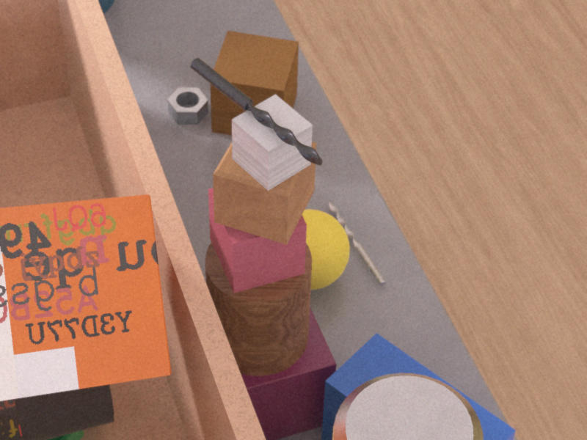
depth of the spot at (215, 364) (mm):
530
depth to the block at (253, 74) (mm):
752
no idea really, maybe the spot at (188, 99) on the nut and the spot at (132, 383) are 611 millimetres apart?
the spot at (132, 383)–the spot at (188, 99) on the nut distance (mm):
192
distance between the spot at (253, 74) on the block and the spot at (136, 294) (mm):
247
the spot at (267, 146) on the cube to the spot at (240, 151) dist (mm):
19
